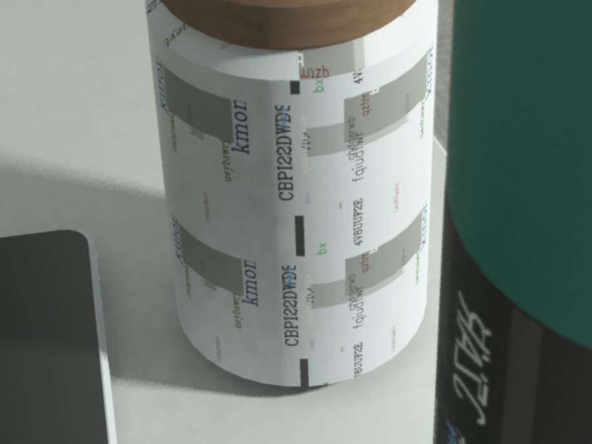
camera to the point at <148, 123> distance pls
about 52.5 cm
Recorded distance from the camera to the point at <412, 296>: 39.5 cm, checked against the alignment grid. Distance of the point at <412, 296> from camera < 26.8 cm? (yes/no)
no
